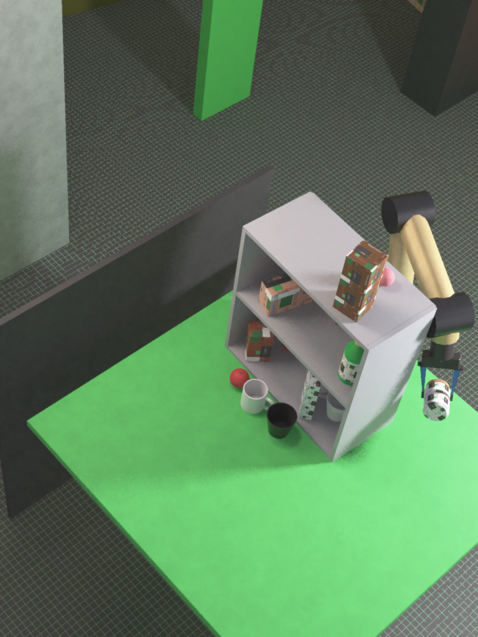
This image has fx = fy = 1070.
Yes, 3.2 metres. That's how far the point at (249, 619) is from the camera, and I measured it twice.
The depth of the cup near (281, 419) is 3.64 metres.
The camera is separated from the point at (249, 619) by 3.2 metres.
